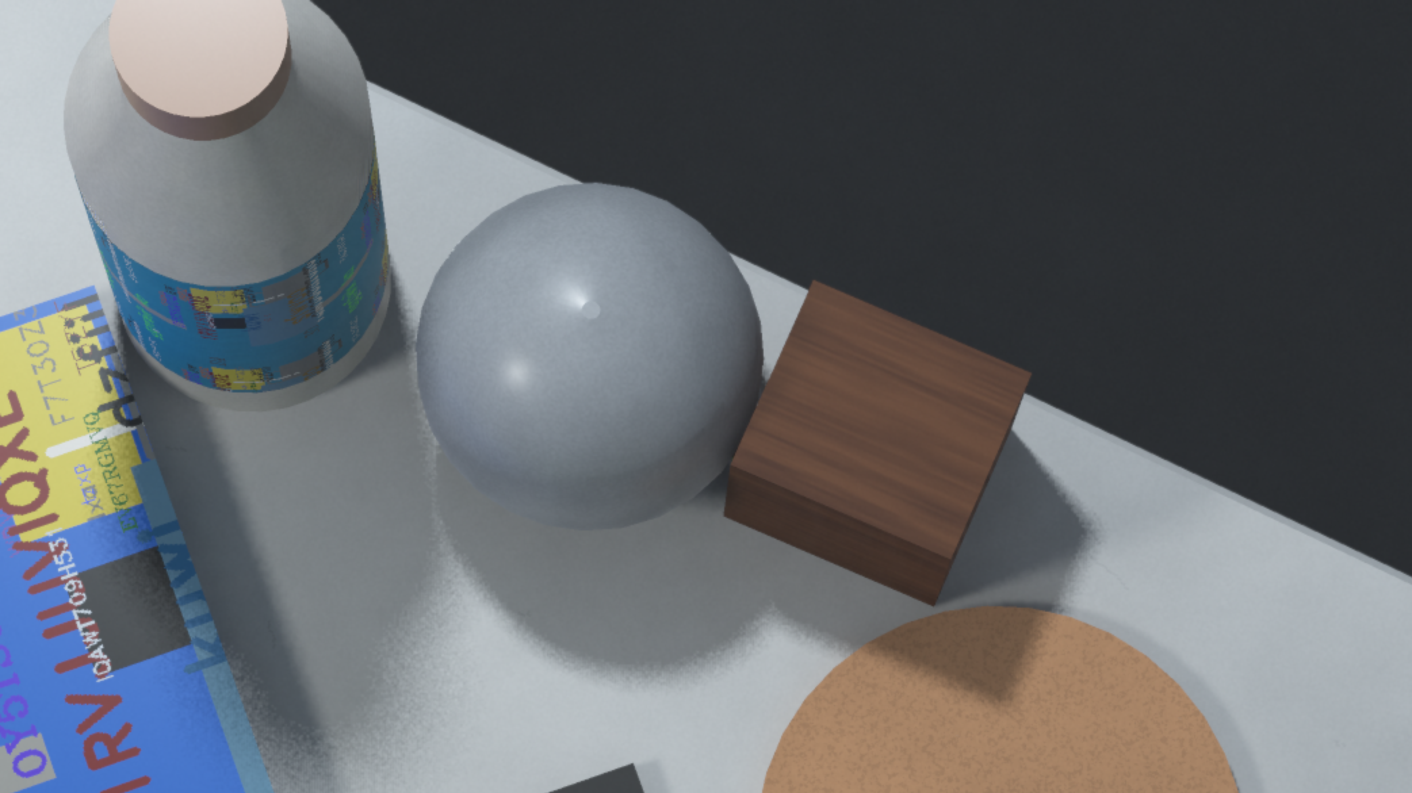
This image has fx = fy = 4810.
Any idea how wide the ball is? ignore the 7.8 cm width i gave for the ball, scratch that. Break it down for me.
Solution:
Depth ≈ 91.0 cm
Endpoints: (417, 369), (761, 344)
Size in pixels = √((761 - 417)² + (369 - 344)²) = 345 px
True size = depth × size in pixels / focal length = 91.0 × 345 / 4810 = 6.5 cm
